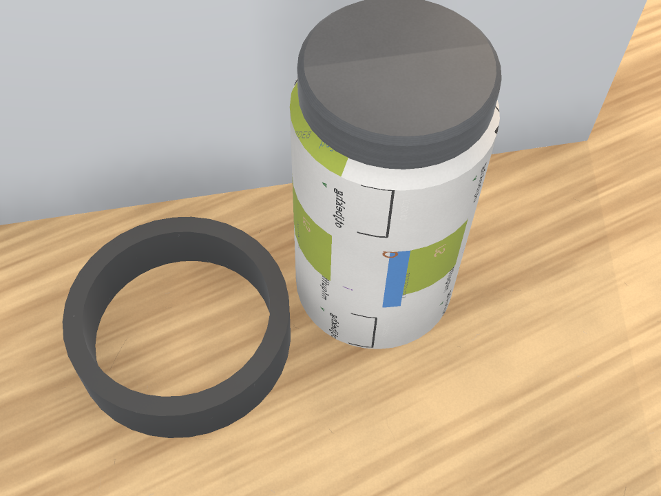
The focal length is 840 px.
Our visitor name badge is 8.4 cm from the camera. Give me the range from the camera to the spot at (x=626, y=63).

45.4 cm.

